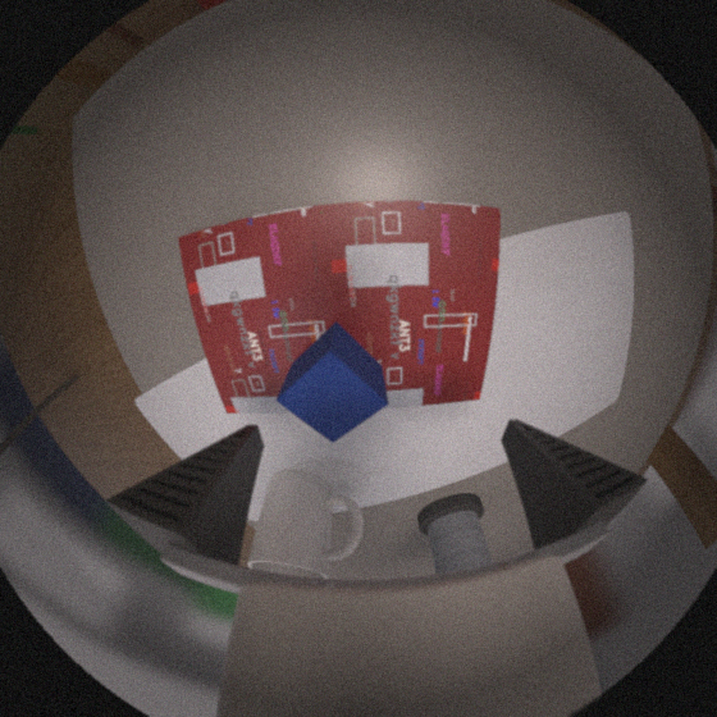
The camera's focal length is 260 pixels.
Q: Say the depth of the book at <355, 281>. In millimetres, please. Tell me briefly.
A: It's 148 millimetres away.
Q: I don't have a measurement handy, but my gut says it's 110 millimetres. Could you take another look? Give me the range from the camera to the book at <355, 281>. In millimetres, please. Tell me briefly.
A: 148 millimetres from the camera.
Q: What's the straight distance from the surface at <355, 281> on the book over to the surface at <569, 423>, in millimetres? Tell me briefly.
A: Roughly 288 millimetres in a straight line.
